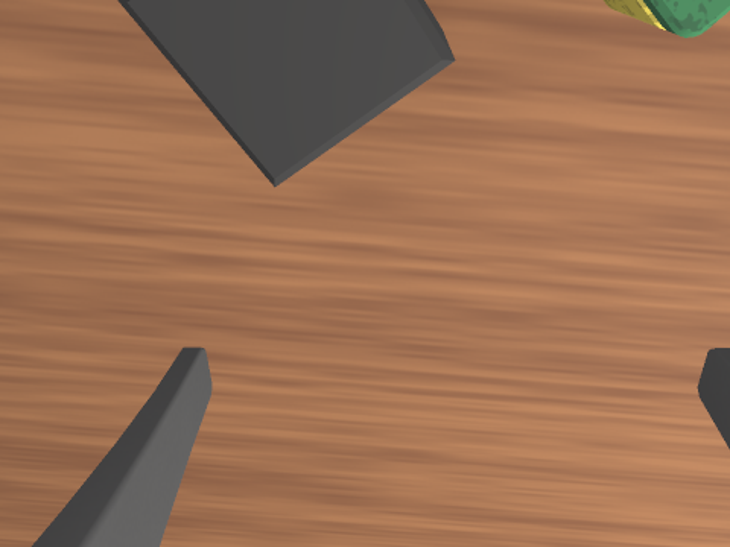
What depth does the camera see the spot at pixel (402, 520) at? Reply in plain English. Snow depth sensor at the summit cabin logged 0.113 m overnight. 0.186 m, roughly.
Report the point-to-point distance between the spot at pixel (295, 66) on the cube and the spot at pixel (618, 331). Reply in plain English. My estimate is 0.103 m.
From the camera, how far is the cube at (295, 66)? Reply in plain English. About 0.089 m from the camera.
